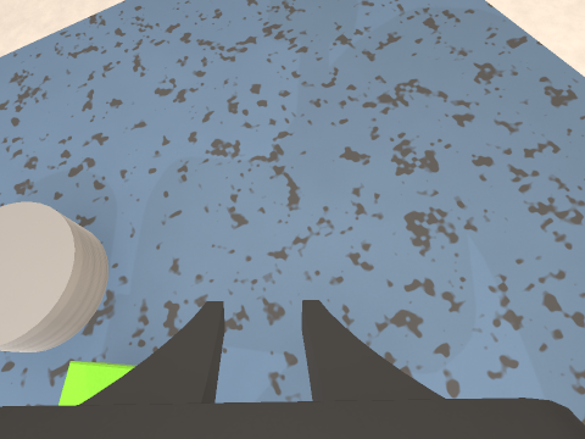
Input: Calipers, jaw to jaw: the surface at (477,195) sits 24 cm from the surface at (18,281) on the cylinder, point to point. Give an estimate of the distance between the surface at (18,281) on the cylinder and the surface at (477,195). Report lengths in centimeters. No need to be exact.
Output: 24
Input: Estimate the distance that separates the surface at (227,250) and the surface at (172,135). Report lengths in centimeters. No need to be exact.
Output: 9
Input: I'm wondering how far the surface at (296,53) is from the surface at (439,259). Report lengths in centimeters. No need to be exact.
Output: 17
